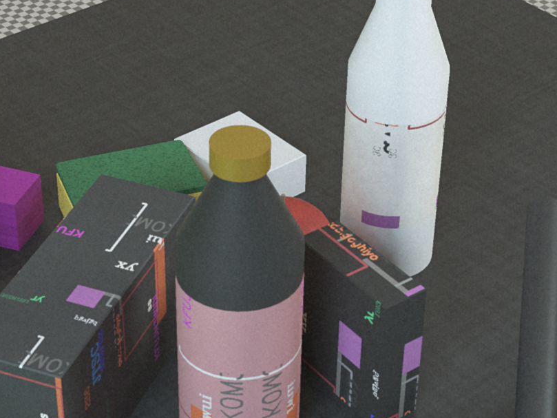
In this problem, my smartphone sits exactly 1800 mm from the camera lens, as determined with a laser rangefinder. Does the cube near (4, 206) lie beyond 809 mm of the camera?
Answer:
yes
